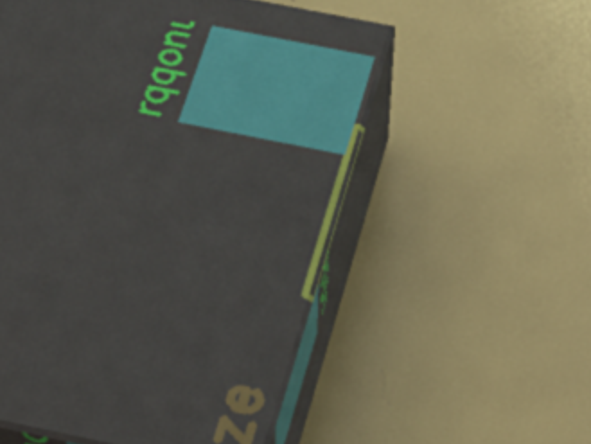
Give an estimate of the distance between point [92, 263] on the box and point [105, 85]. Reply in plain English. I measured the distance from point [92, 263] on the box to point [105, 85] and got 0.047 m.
A straight line from point [92, 263] on the box to point [105, 85] would be 0.047 m long.

